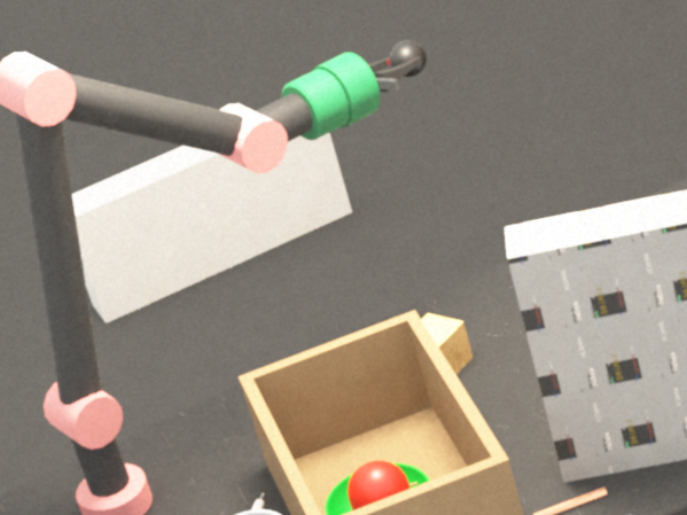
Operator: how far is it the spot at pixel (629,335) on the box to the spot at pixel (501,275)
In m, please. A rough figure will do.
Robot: 0.5 metres
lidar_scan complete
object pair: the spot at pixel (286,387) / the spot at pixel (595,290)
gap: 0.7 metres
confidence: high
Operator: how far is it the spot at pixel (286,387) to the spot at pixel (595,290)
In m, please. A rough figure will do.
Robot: It comes to 0.7 metres.
